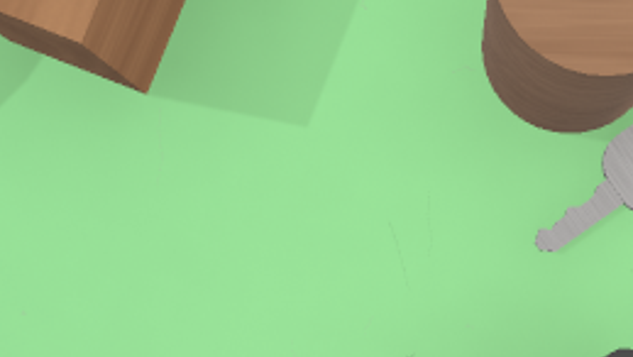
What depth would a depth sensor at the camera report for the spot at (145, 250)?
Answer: 313 mm
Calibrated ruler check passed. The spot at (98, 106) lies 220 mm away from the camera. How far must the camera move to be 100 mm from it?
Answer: 120 mm
